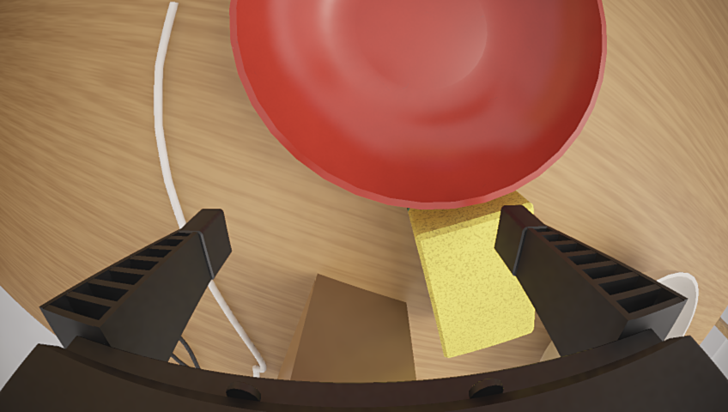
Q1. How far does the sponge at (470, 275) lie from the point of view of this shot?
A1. 5.3 inches

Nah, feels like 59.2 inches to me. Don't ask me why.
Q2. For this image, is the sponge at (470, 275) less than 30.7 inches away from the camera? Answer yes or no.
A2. yes

